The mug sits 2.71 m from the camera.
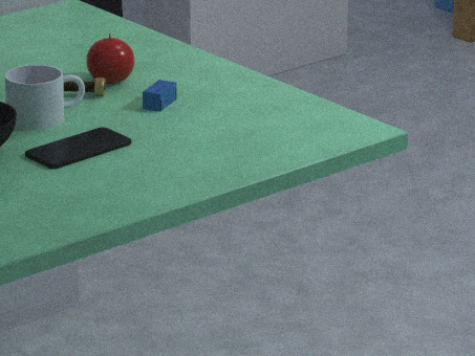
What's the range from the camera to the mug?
2.71 m
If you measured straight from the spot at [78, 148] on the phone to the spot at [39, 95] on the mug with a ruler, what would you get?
0.12 m
